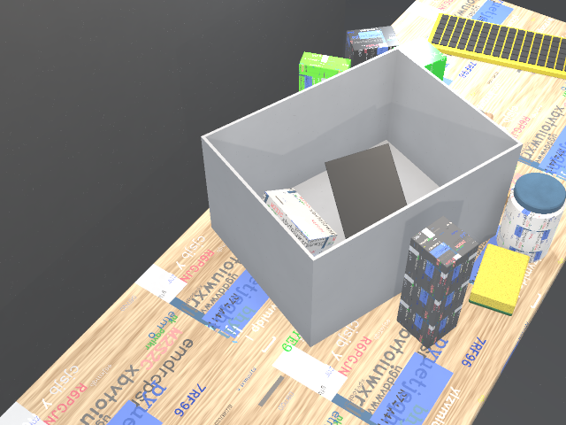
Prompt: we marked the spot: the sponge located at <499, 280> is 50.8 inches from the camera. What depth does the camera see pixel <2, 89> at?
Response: approximately 49.3 inches

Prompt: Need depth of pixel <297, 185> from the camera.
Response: approximately 57.9 inches

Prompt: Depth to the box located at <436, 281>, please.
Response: approximately 44.2 inches

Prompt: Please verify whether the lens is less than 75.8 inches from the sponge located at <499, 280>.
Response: yep

